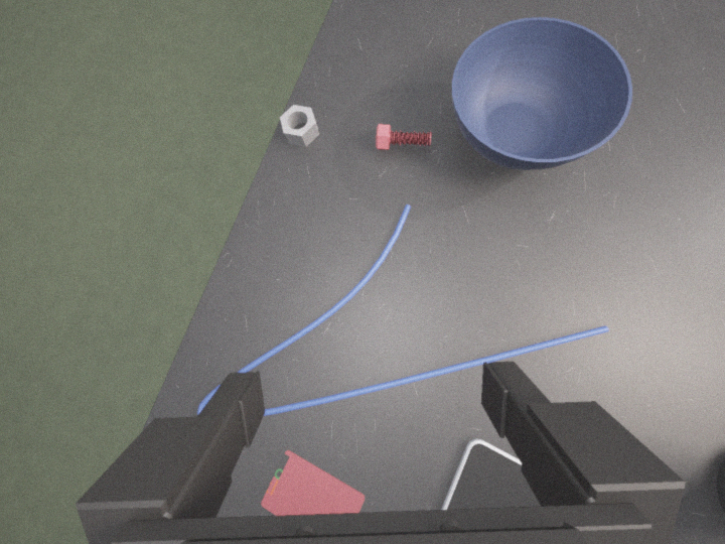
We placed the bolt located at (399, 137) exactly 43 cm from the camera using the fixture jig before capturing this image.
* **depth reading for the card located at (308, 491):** 36 cm.
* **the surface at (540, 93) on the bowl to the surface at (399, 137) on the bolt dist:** 21 cm.
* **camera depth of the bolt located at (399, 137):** 43 cm.
